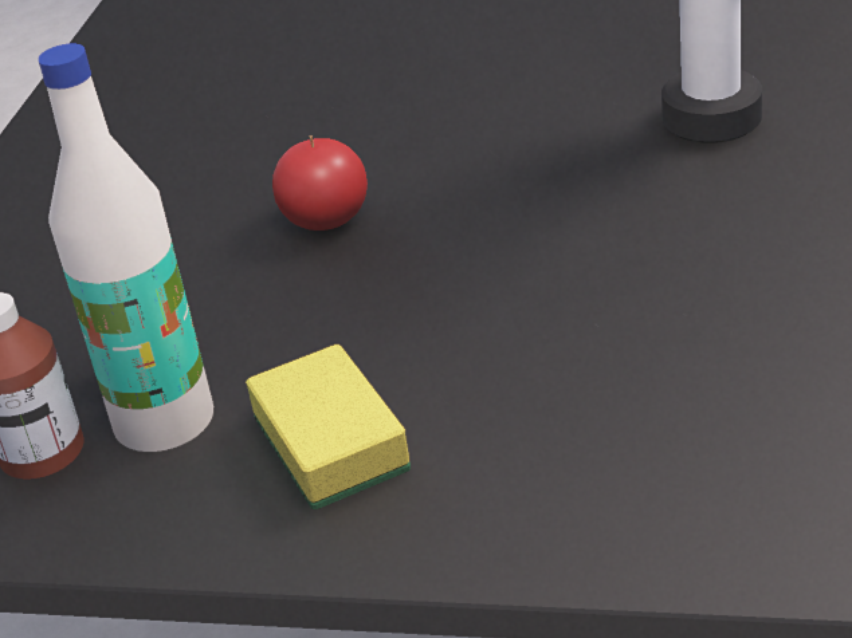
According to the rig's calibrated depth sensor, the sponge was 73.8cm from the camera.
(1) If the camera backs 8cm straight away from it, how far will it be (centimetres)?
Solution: It works out to 81.8cm.
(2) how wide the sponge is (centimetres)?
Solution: 6cm wide.
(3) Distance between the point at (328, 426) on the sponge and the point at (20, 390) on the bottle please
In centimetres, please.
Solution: Straight line: 16cm.
